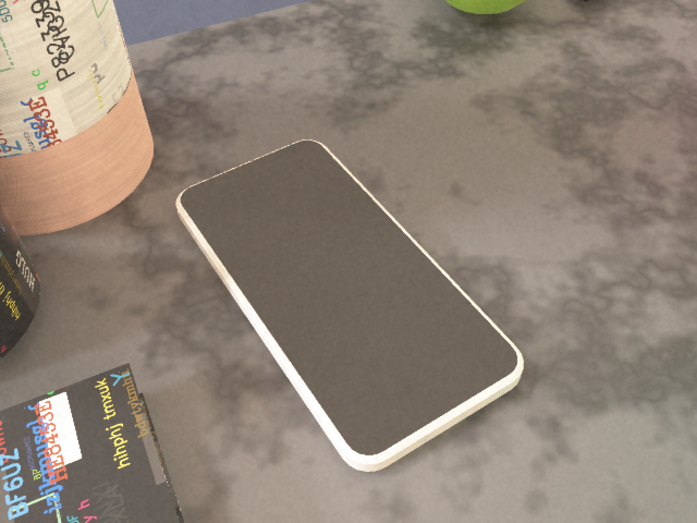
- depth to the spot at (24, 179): 10.7 inches
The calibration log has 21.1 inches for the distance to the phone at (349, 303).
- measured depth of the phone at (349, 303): 21.1 inches
